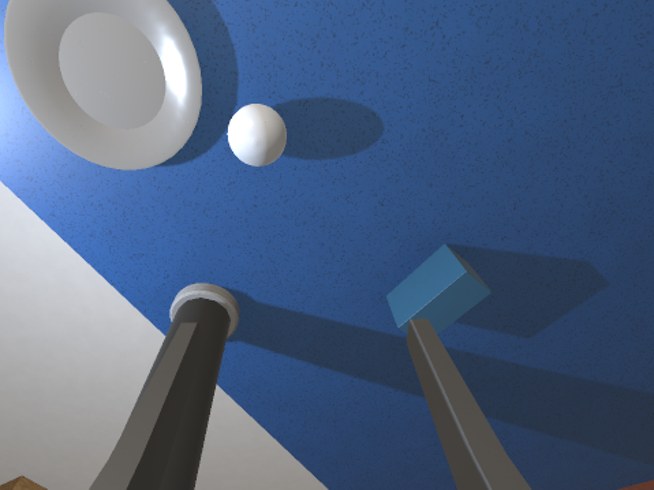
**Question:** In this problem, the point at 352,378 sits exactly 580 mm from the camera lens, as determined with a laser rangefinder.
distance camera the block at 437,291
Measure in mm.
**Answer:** 432 mm

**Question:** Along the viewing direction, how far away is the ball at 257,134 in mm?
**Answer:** 338 mm

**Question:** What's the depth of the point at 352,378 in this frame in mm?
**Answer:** 580 mm

